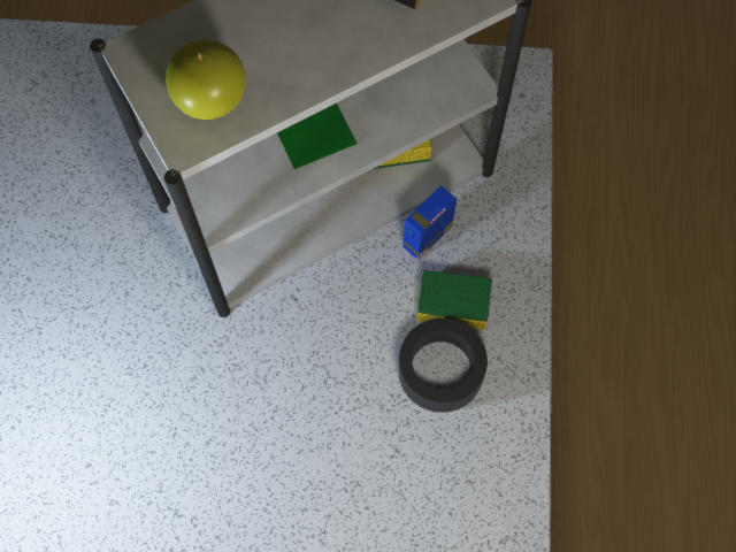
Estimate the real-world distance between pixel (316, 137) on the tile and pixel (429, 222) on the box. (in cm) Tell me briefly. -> About 18.7 cm apart.
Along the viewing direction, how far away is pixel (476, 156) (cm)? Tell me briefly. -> 146.1 cm, roughly.
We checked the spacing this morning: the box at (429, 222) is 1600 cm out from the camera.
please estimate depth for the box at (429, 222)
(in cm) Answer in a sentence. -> Roughly 134.8 cm. The 1600 cm figure must have the wrong number or unit.
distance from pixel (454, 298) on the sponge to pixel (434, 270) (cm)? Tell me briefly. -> Around 6.9 cm, point to point.
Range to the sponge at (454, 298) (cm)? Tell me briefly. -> Close to 136.2 cm.
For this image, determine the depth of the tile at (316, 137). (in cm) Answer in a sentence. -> It's about 126 cm away.
